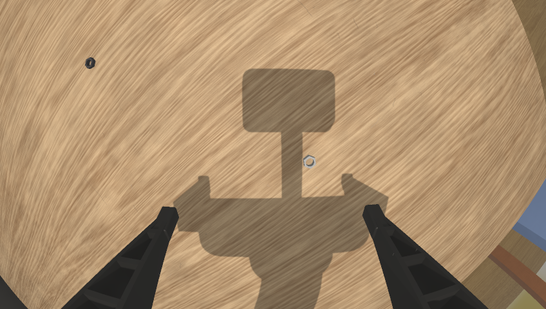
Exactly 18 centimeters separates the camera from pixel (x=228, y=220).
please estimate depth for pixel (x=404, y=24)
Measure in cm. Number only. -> 14.7
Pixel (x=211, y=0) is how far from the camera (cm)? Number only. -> 14
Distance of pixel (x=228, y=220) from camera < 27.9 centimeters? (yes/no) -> Yes
